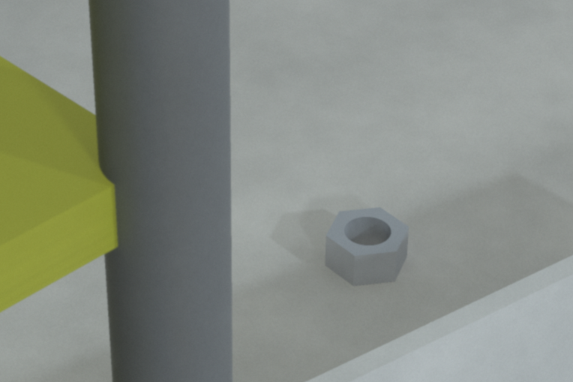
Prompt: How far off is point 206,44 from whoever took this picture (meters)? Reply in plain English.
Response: Looks like 0.27 m.

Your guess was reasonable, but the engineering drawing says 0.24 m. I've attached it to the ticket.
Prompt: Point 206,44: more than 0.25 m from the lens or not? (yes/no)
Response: no

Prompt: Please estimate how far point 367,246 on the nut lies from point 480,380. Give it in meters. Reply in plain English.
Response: 0.08 m

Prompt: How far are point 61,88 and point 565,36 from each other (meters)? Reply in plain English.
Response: 0.19 m

